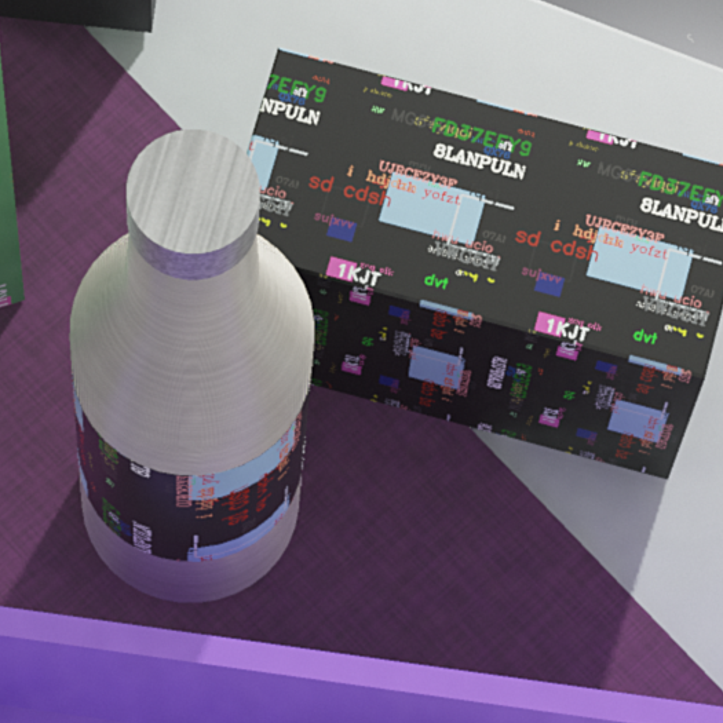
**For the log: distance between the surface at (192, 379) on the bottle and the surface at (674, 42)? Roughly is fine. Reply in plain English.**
Looks like 38 inches.

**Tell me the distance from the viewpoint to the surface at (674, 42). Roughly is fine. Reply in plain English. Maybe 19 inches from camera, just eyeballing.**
76 inches or so.

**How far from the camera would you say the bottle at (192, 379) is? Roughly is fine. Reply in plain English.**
Roughly 39 inches from the viewpoint.

